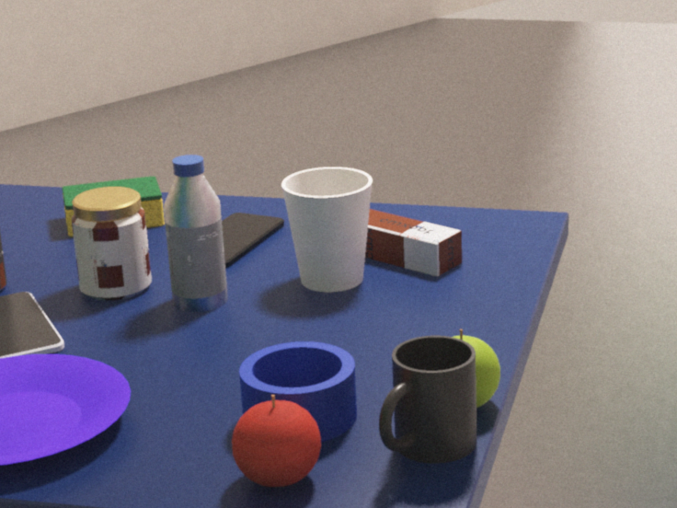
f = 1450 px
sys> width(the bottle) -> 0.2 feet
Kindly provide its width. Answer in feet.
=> 0.2 feet.
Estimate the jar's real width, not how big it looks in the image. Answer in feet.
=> Roughly 0.3 feet.
